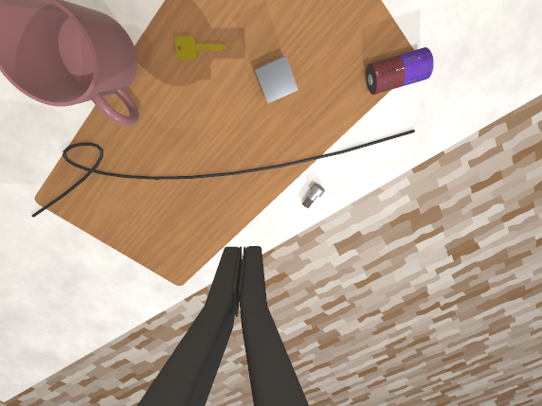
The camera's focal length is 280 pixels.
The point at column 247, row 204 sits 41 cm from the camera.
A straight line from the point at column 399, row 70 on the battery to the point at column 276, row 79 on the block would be 13.6 cm long.
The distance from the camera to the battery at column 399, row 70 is 30.7 cm.
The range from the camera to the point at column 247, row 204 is 41 cm.
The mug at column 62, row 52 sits 30.6 cm from the camera.
